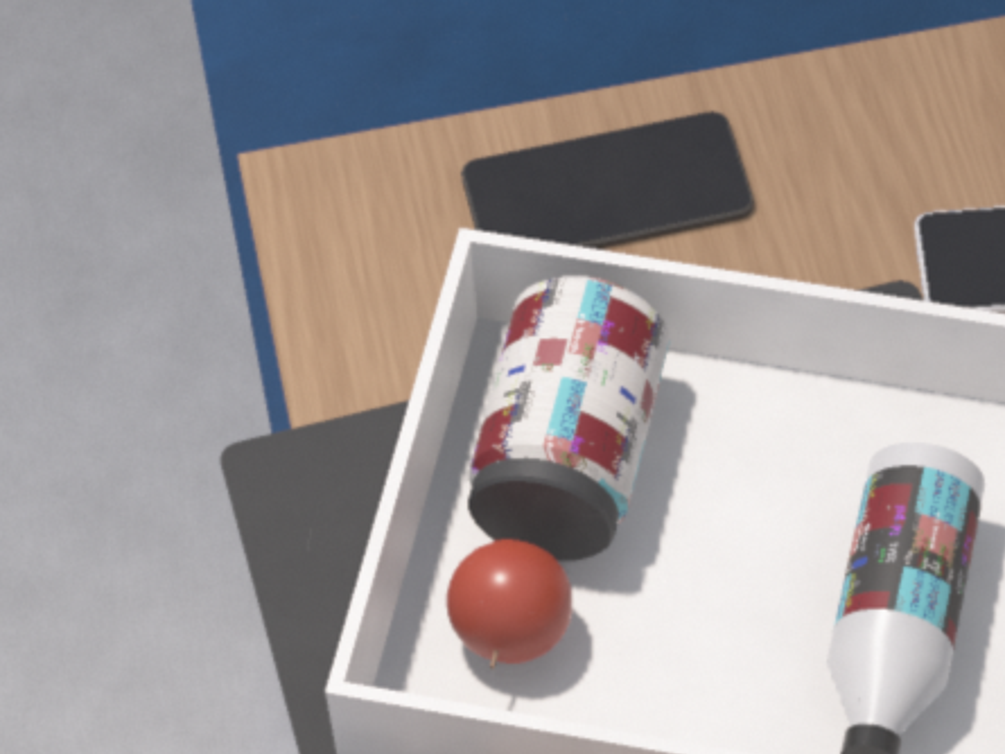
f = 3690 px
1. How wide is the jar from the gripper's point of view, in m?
0.08 metres
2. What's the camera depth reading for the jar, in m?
1.95 metres
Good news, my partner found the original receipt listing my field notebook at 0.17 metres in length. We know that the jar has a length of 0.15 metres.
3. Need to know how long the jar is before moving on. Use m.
0.15 metres
